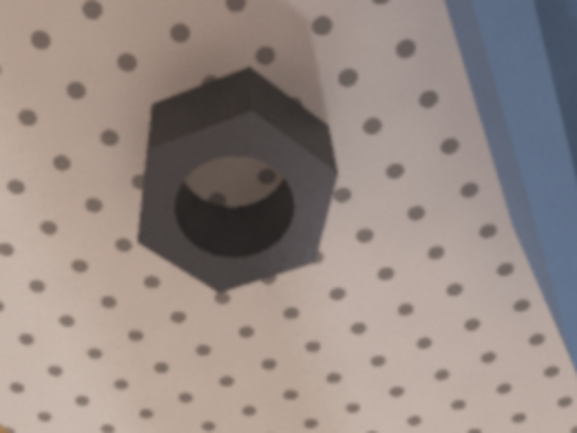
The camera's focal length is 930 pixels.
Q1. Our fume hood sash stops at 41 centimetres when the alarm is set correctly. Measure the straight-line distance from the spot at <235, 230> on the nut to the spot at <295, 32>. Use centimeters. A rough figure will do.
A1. Roughly 4 centimetres.

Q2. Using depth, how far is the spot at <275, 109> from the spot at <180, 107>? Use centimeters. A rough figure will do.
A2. 2 centimetres or so.

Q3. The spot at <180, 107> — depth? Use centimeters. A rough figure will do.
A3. Its depth is about 19 centimetres.

